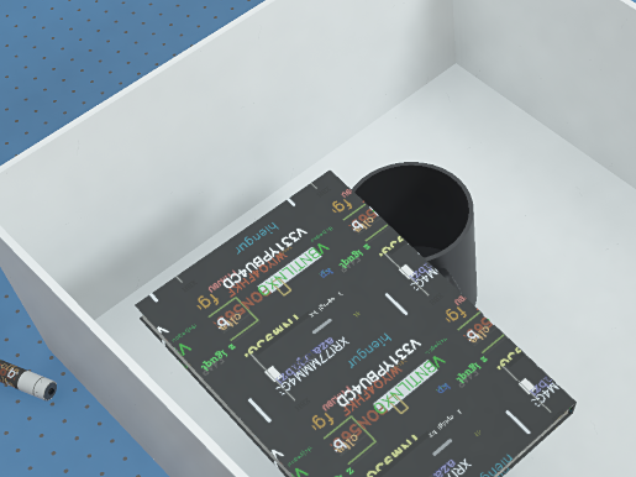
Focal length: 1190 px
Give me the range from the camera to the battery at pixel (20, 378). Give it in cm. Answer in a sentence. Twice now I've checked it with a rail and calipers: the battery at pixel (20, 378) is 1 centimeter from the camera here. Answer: I think there's been a mix-up: it looks like 84.2 centimeters, not 1 centimeter.
